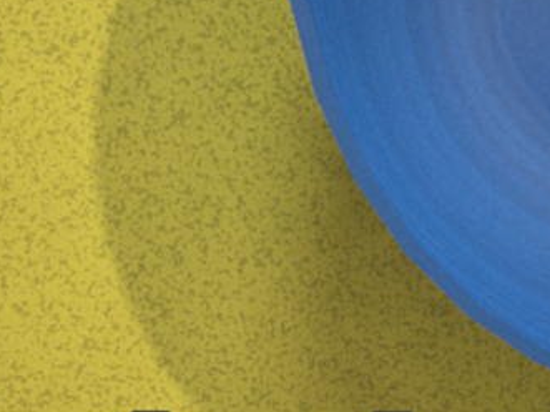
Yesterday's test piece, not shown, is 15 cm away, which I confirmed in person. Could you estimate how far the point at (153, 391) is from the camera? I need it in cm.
15.4
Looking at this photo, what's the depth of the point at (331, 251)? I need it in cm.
15.4
